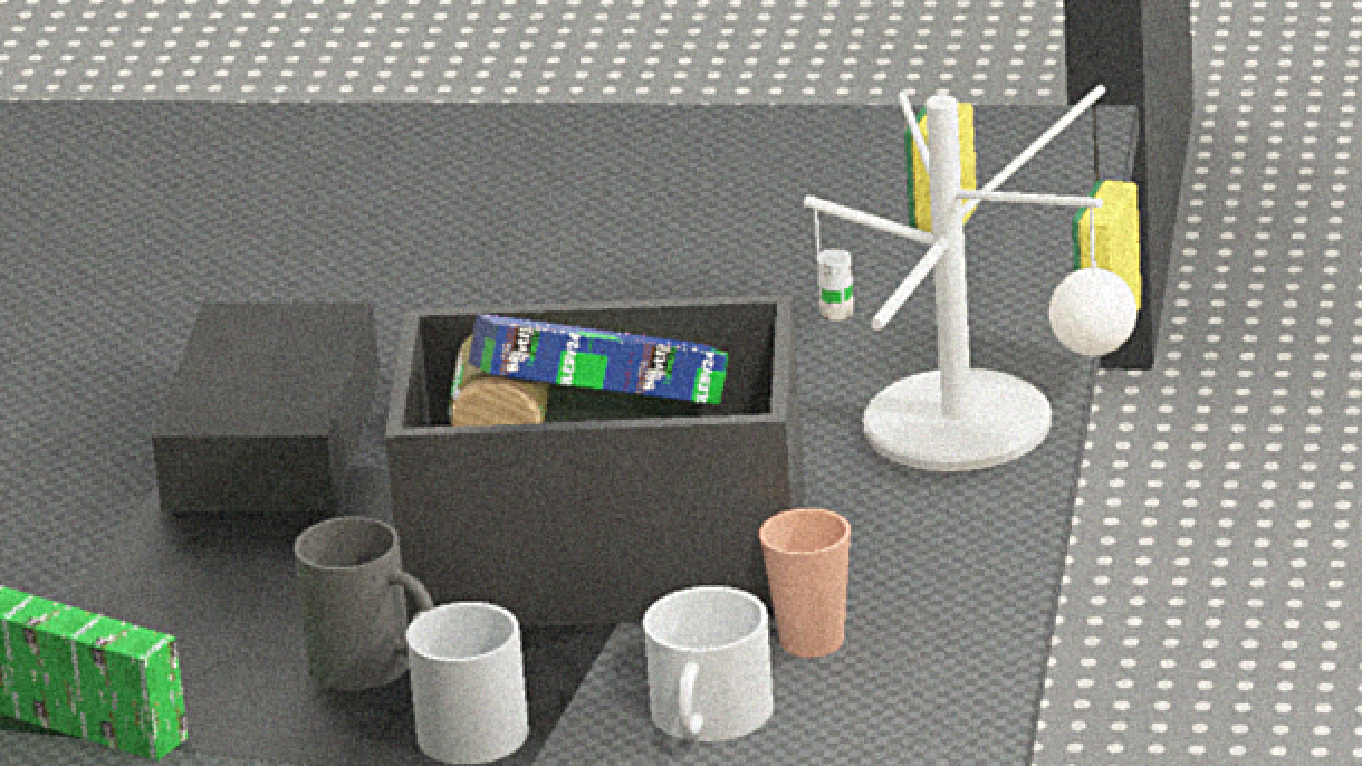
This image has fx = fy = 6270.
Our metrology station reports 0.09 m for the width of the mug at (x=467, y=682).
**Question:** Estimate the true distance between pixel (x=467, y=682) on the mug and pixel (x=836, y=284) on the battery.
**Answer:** Approx. 0.62 m.

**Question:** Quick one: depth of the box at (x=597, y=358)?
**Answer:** Approx. 5.44 m.

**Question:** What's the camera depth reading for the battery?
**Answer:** Approx. 5.66 m.

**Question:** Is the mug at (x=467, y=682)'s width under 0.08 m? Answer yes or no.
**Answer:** No.

